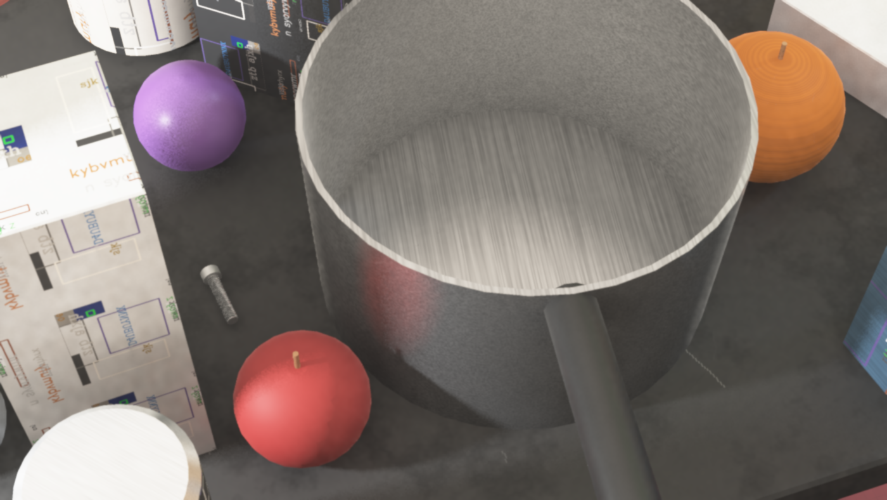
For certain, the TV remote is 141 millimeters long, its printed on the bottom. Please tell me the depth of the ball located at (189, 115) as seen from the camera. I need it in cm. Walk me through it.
Physical span: about 5.5 cm
Endpoints: (139, 140), (238, 91)
Span in pixels = sqrt((238 - 139)^2 + (140 - 91)^2) = 110 px
Focal length: about 1380 px
Distance = focal length * physical span / span in pixels = 1380 * 5.5 / 110 = 69.0 cm
